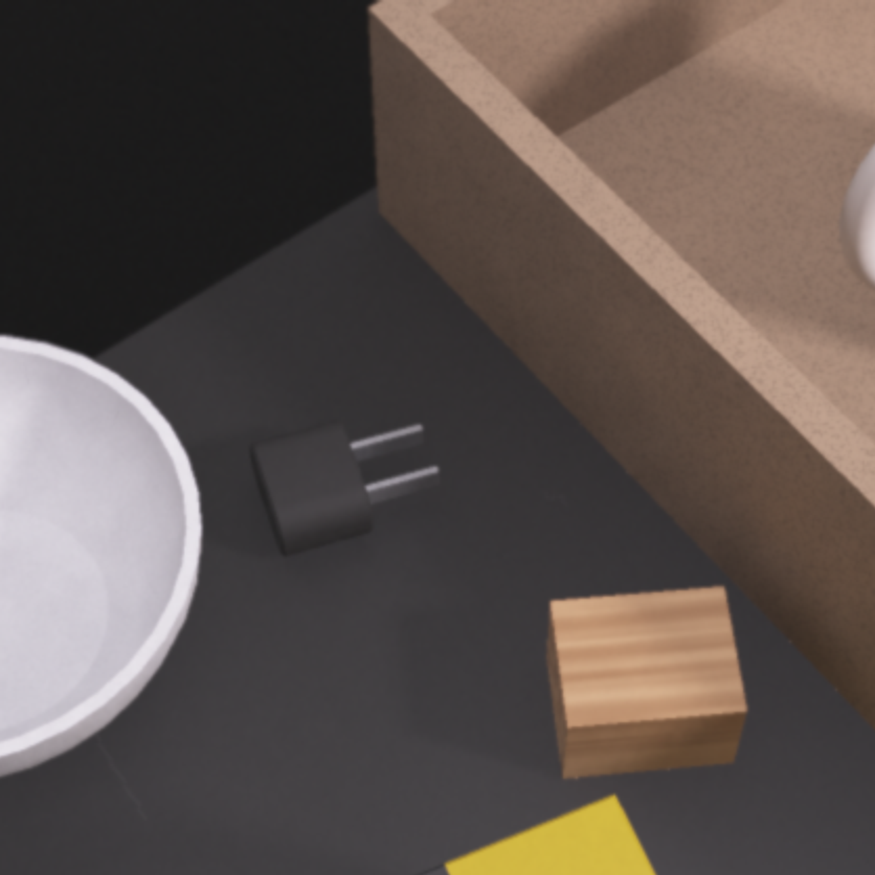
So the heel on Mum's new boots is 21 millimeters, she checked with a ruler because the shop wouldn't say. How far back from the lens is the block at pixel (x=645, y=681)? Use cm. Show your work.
Actual size ≈ 4.1 cm
Edge pixels: (552, 690), (737, 673)
Apparent size = √((737 − 552)² + (690 − 673)²) = 186 px
Focal length ≈ 2110 px
Distance = focal length × actual size / apparent size = 2110 × 4.1 / 186 = 46.5 cm
